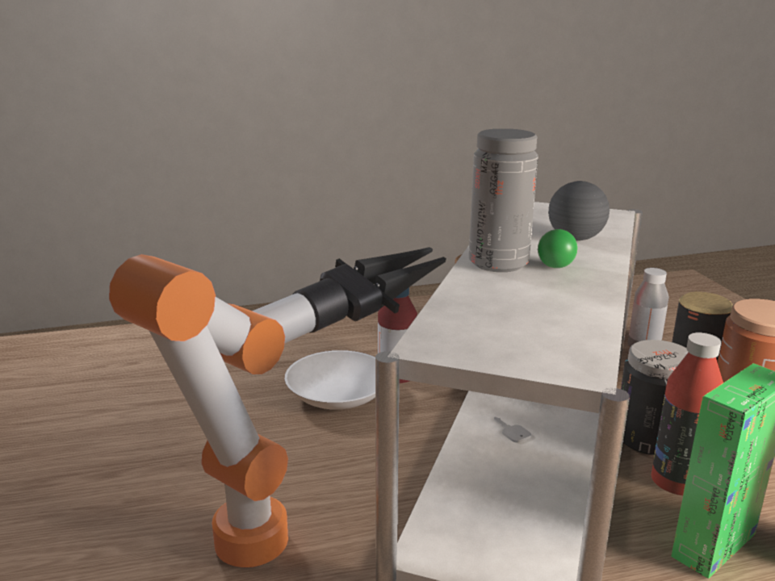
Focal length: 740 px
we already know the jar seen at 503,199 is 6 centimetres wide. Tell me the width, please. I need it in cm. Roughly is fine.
6 centimetres

